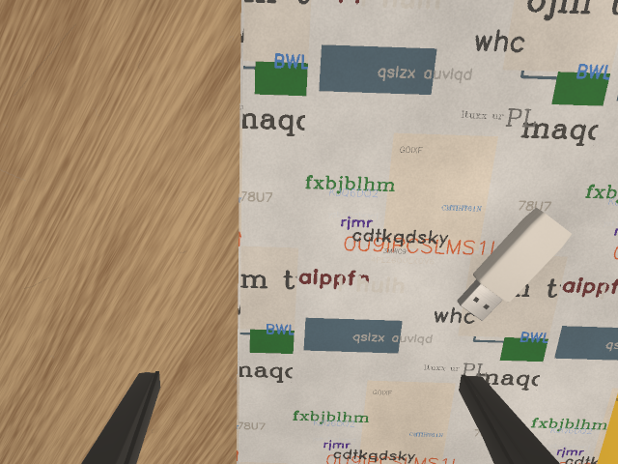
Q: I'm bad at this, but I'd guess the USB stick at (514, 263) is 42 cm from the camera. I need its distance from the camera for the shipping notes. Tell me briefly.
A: It's 20.6 cm away.
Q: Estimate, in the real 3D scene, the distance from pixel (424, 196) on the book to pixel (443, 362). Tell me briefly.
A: Just about 7.4 cm.
